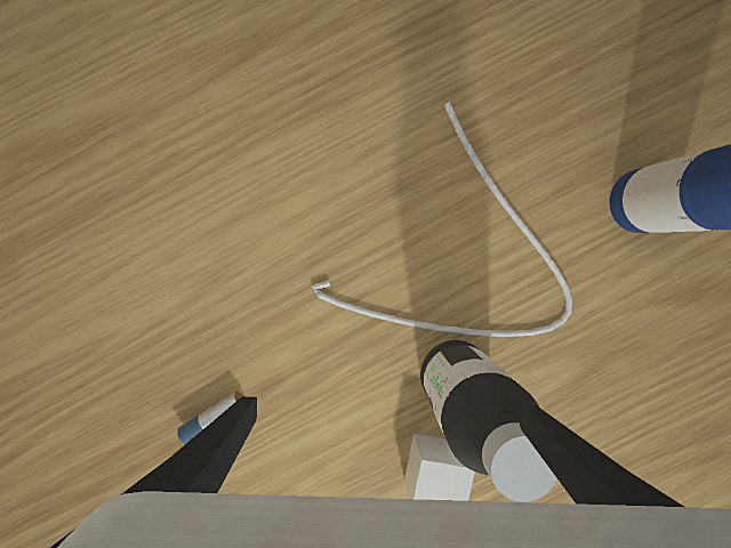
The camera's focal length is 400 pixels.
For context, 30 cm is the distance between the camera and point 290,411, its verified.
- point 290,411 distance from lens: 30 cm
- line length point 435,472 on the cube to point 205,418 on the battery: 16 cm
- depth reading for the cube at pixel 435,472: 27 cm
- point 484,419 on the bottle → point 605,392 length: 17 cm
